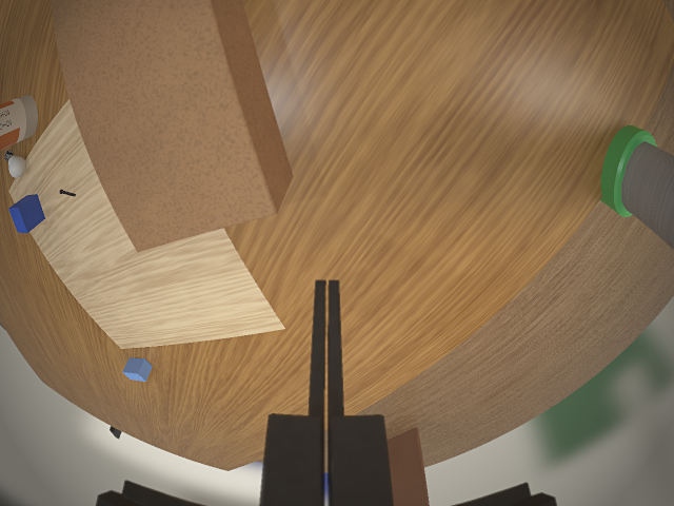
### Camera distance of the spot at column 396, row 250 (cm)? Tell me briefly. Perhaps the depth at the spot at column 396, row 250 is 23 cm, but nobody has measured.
21 cm or so.

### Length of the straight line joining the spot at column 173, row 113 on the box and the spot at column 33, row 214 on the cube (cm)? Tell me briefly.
26 cm

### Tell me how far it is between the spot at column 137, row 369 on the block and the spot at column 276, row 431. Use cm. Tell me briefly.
I'd say 37 cm.

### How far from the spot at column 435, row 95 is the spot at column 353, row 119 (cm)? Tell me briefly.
Around 5 cm, point to point.

